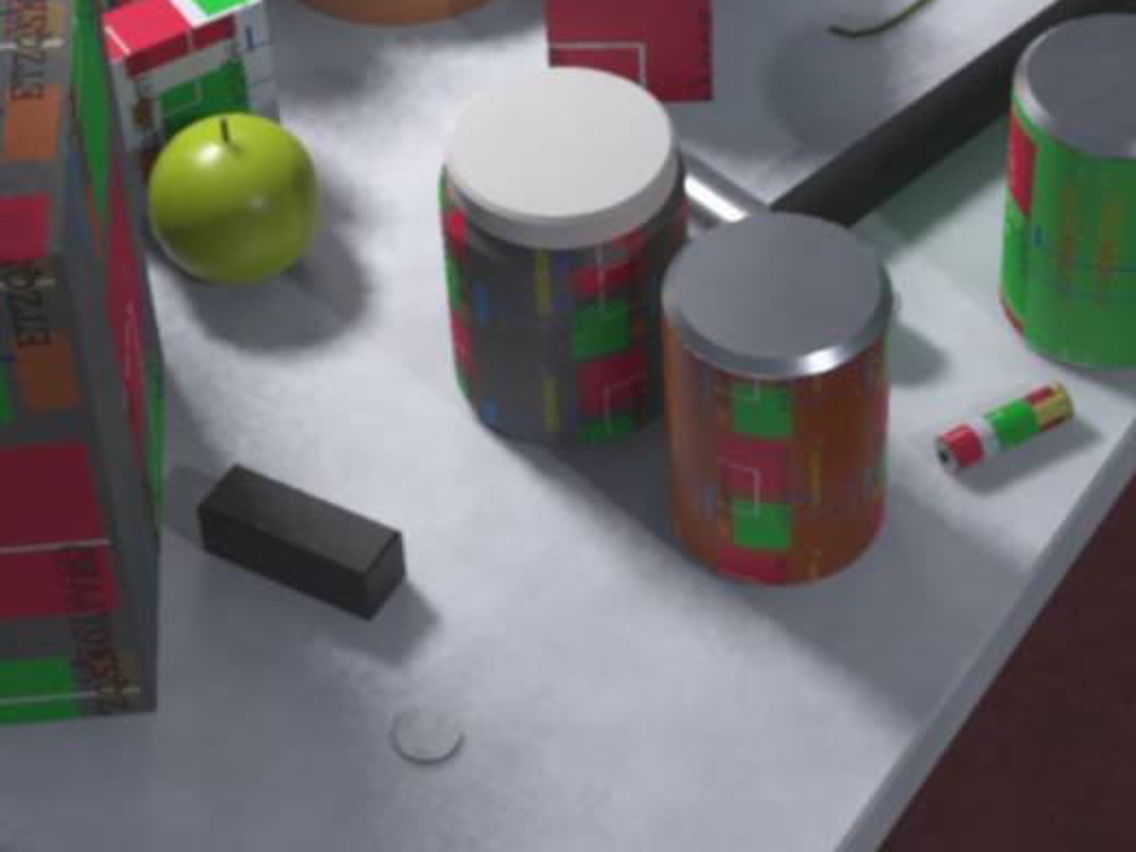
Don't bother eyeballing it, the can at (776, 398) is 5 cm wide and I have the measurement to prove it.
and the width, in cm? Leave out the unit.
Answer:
5
